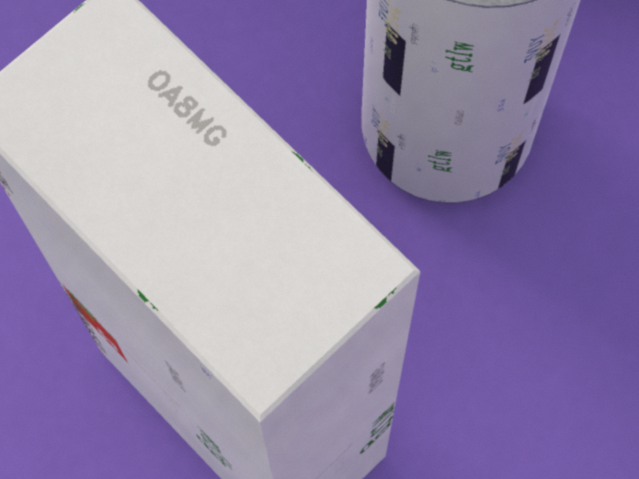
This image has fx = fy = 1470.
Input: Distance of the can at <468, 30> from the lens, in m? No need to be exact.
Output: Estimated at 0.34 metres.
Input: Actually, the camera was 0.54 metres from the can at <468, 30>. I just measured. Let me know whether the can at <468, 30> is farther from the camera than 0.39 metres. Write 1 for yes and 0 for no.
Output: 1
